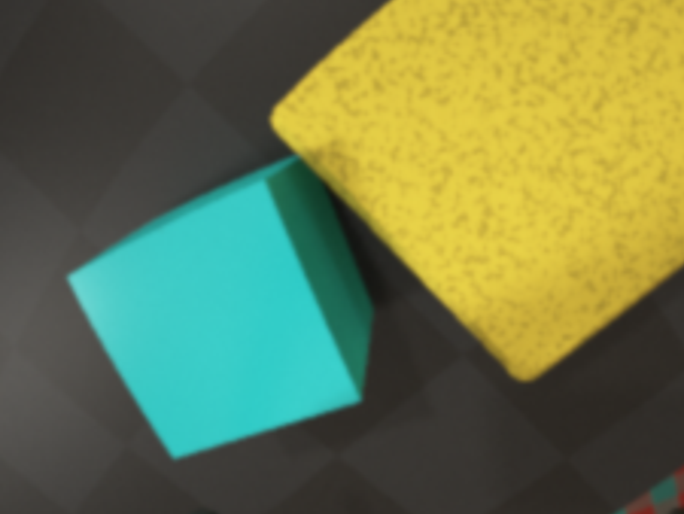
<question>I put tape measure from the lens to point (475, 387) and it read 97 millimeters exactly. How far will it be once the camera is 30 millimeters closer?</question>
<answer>That comes to 67 millimeters.</answer>
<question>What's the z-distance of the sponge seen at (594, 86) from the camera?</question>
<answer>The camera is 60 millimeters from the sponge seen at (594, 86).</answer>
